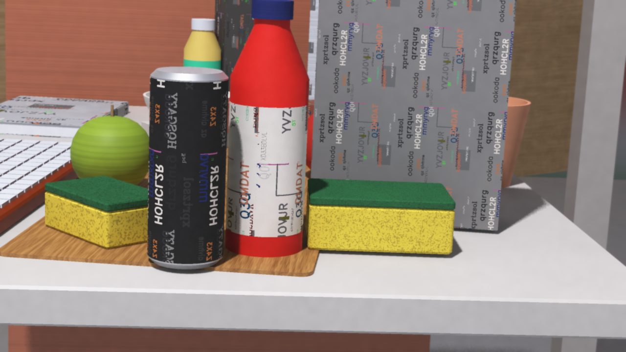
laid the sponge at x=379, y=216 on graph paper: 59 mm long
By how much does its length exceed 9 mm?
It works out to 50 mm.
